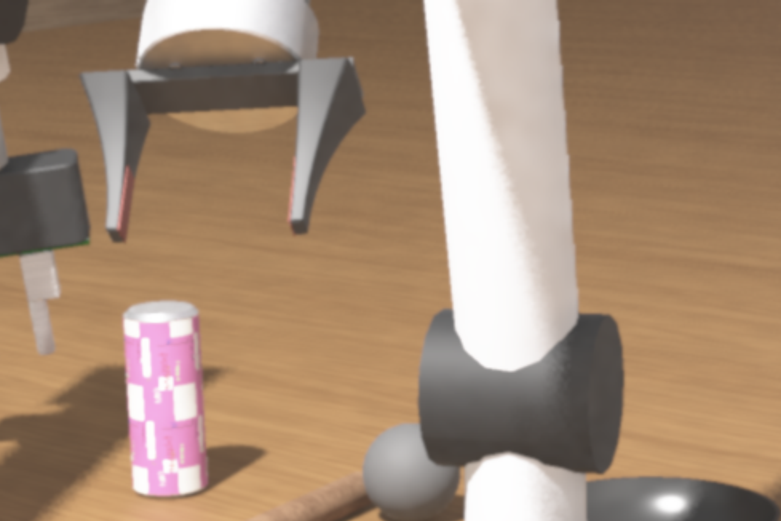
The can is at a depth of 1.8m.
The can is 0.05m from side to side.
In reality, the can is 0.05m wide.
